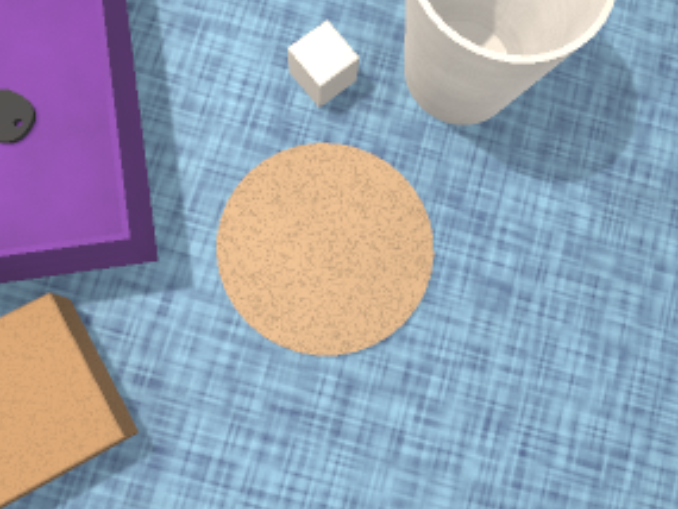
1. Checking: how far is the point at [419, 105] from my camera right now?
That's 31.6 centimeters.
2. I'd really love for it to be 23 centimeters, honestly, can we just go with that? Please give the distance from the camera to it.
Looks like 31.6 centimeters.
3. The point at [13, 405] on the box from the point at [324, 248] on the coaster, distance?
Just about 14.6 centimeters.
